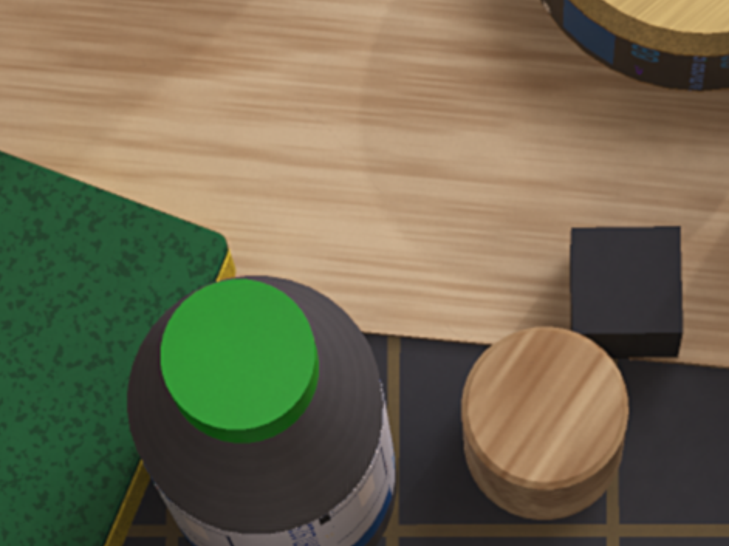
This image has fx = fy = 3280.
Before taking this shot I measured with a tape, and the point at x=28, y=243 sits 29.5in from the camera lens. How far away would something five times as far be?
Going by the figure you gave, it's 147.5in.

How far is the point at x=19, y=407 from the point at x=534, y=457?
It comes to 4.6in.

